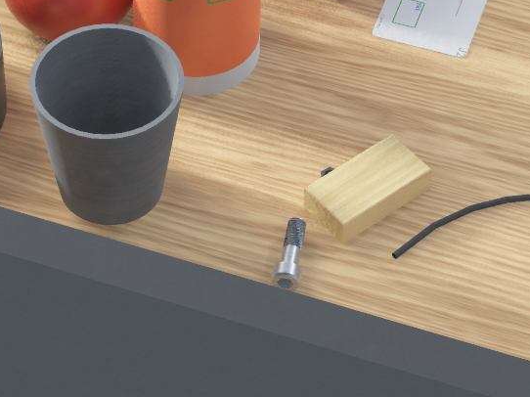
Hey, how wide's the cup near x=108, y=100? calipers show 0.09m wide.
0.09m
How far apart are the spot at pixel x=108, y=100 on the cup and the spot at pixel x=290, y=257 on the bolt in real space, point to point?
0.16m
